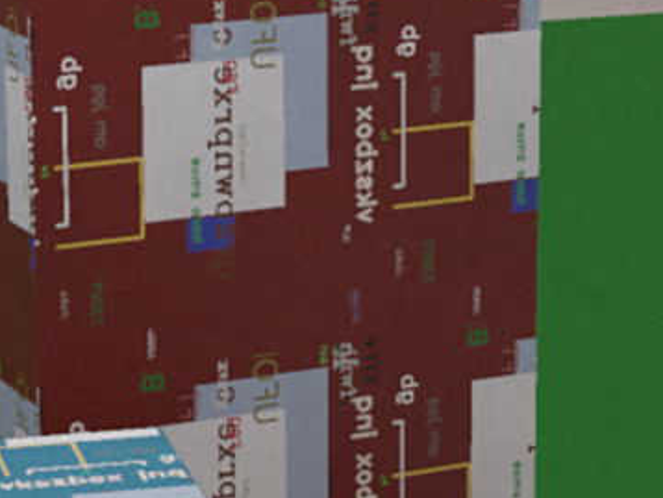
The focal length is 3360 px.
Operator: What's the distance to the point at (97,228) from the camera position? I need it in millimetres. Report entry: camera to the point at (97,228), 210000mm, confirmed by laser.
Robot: Roughly 1075mm. The 210000mm figure must have the wrong number or unit.
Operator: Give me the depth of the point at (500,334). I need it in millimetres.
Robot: roughly 1151mm
